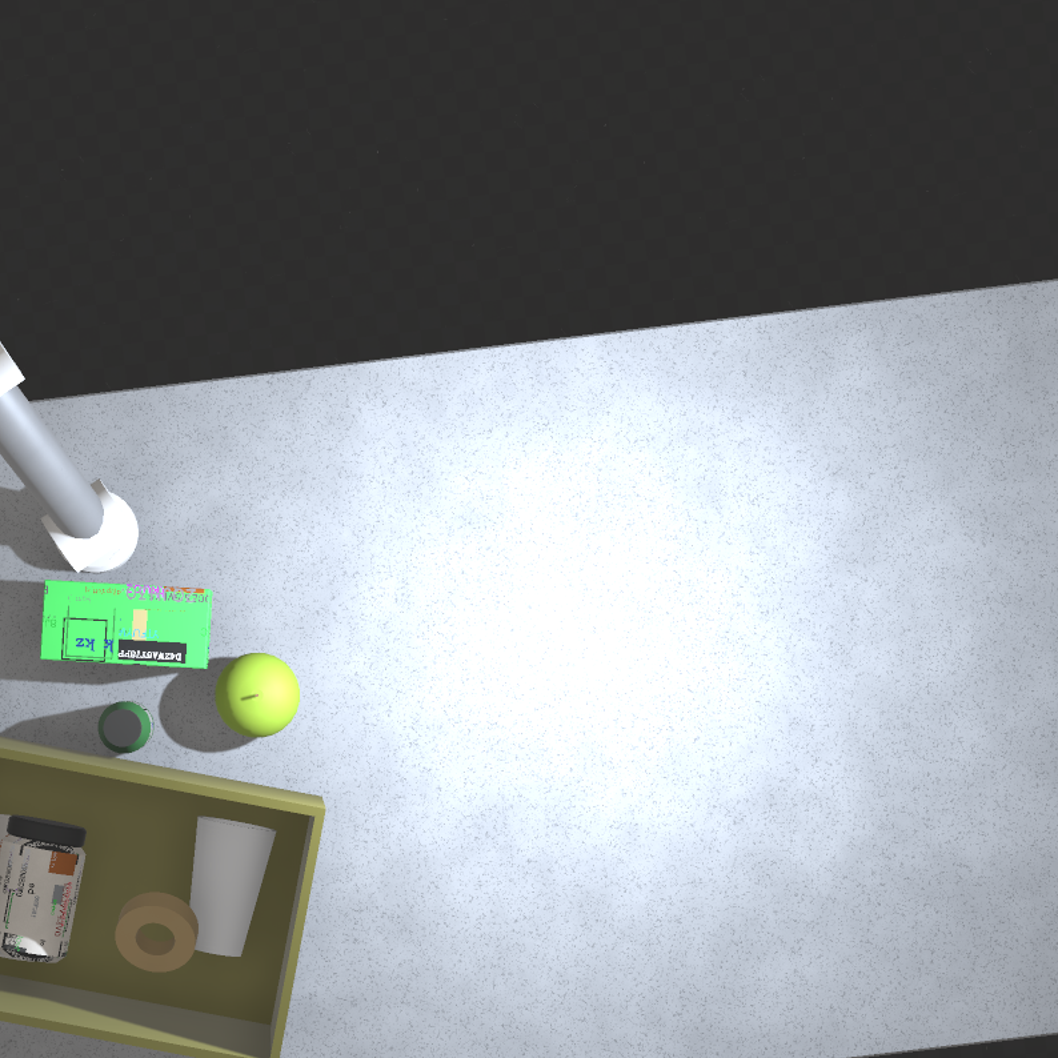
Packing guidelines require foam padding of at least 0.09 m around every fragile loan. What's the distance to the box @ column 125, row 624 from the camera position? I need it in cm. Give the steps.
True size ~ 6.2 cm
Edges: (124, 662), (128, 585)
Size in the image = sqrt((128 - 124)**2 + (662 - 585)**2) = 77 px
Focal length ~ 2750 px
Depth = focal length * true size / size in the image = 2750 * 6.2 / 77 = 221.4 cm
